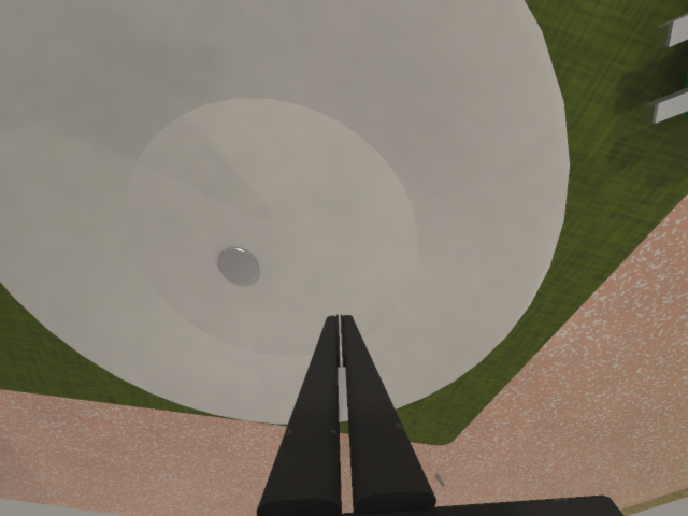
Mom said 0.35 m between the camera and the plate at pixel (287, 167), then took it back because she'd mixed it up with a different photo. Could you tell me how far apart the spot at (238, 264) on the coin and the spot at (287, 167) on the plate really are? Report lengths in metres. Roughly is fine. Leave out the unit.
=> 0.05
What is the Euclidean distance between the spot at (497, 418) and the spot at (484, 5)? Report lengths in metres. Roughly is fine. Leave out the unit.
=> 0.26
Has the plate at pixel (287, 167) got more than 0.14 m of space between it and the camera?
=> No
